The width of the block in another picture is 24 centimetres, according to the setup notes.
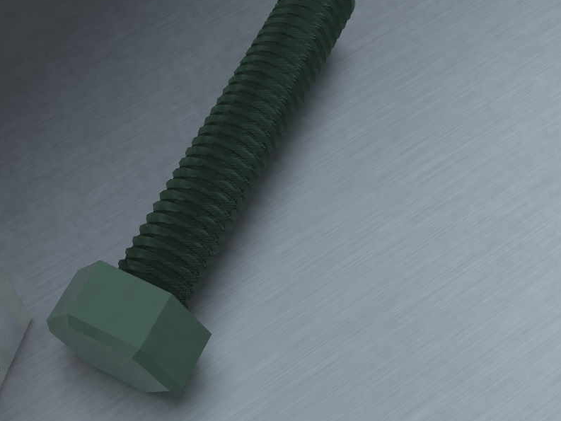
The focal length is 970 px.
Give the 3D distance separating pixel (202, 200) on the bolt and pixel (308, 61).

That's roughly 5 centimetres.

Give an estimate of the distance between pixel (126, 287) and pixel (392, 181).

8.3 centimetres or so.

